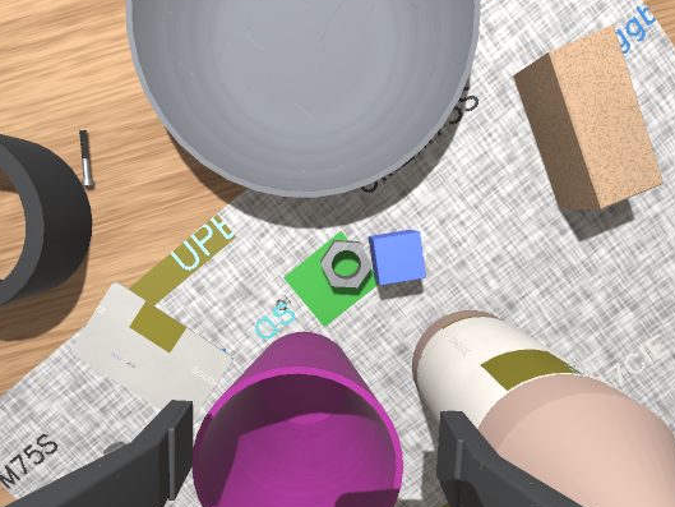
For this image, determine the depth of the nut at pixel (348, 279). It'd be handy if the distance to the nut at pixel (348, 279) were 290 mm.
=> Close to 258 mm.
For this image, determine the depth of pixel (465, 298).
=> It's about 276 mm away.
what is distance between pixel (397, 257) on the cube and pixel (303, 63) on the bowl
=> That's roughly 120 mm.
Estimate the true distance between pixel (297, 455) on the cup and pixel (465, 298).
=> approx 134 mm
